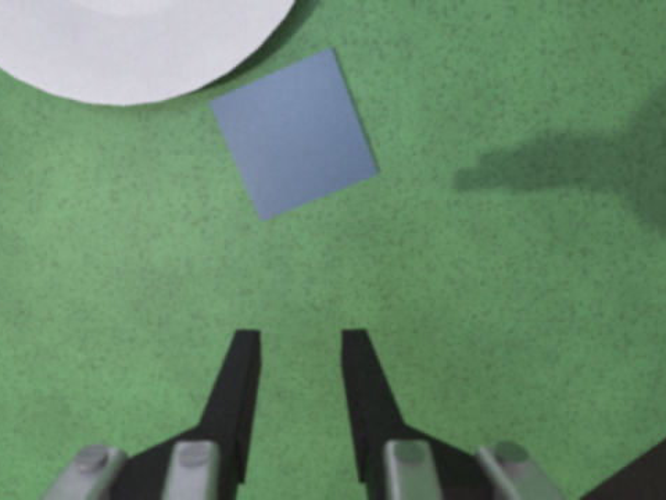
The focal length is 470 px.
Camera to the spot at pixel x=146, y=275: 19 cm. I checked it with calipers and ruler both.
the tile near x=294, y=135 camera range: 17.6 cm
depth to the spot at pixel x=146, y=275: 19 cm
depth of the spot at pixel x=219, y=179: 18.2 cm
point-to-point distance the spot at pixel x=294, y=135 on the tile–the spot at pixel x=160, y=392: 12.6 cm
